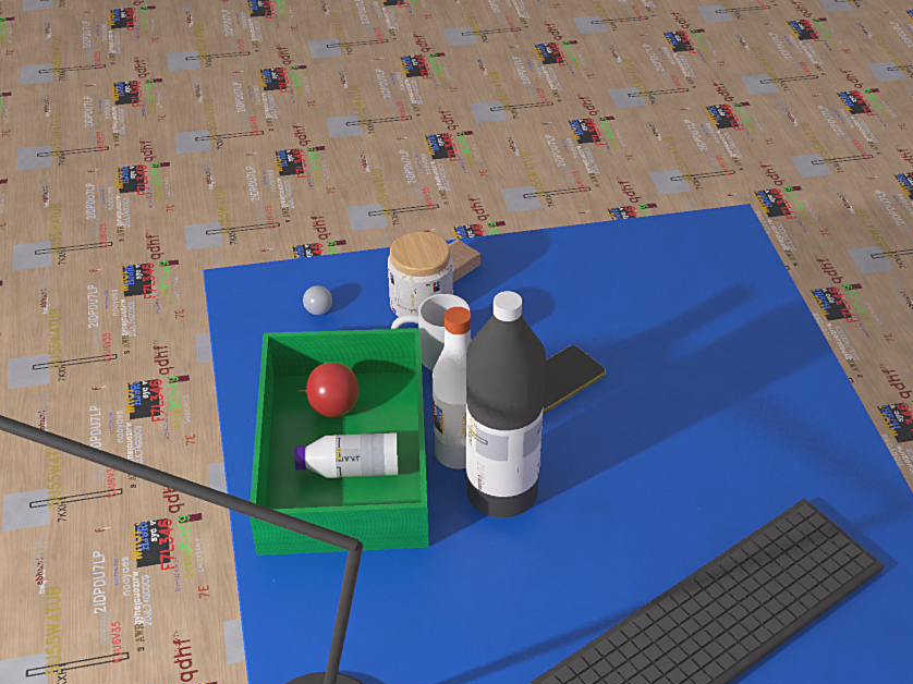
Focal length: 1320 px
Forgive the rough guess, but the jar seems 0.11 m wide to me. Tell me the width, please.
0.08 m
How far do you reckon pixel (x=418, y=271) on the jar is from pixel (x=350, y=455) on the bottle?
0.3 m
